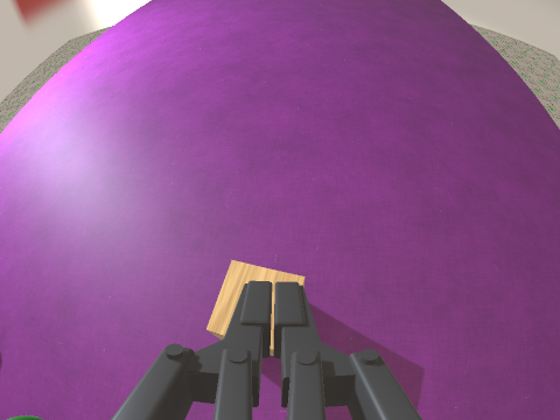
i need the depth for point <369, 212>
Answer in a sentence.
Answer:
The distance from the camera to point <369, 212> is 26.4 cm.
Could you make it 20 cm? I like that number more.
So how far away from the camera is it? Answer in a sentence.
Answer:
The distance between the lens and point <369, 212> is 26.4 cm.
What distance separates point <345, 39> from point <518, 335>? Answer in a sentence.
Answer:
The direct distance between point <345, 39> and point <518, 335> works out to 55.3 cm.
